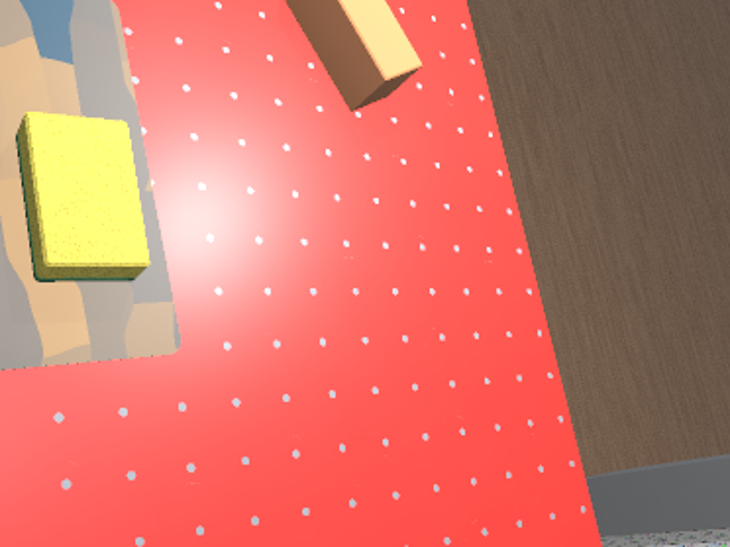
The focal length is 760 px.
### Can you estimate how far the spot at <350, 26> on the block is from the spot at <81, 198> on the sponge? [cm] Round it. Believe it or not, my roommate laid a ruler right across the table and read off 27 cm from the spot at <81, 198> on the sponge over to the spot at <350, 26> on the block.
27 cm

